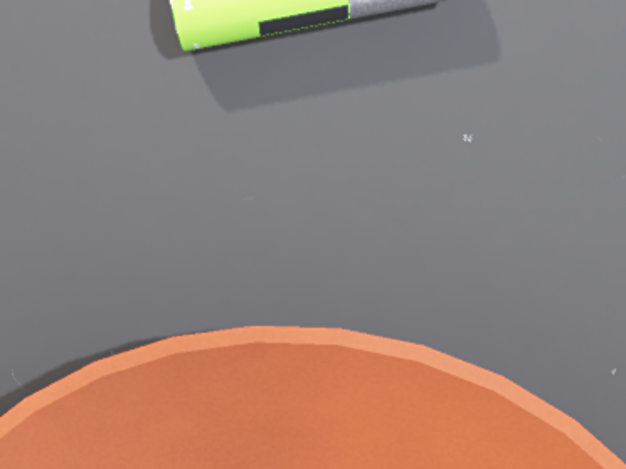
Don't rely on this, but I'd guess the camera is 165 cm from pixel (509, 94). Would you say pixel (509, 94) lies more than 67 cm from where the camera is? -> No
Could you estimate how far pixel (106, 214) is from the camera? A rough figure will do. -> It's roughly 21 cm from the lens.
